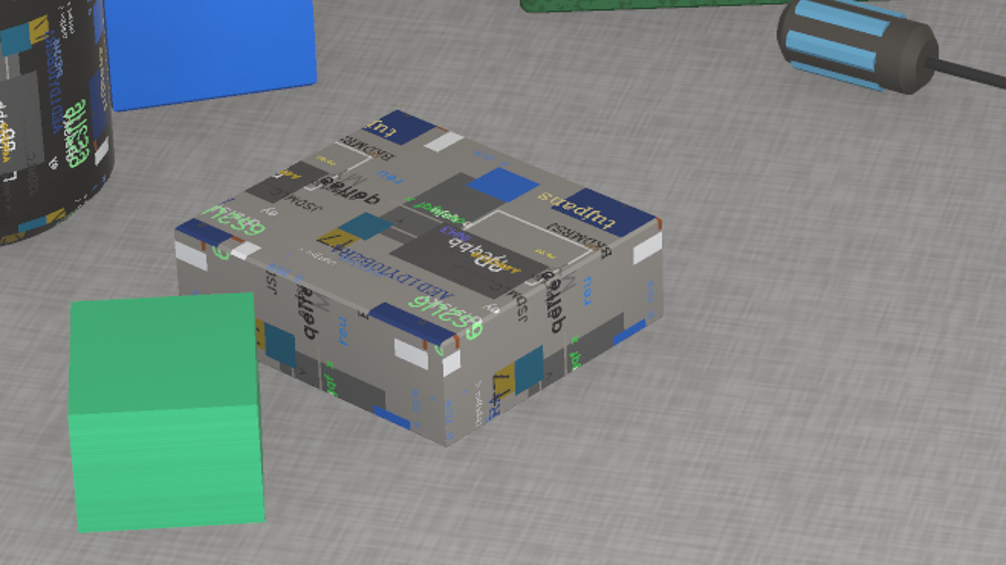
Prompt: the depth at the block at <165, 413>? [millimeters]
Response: 1091 mm or so.

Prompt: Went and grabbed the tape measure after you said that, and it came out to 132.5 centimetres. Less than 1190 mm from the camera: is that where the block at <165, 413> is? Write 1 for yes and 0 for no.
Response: 0

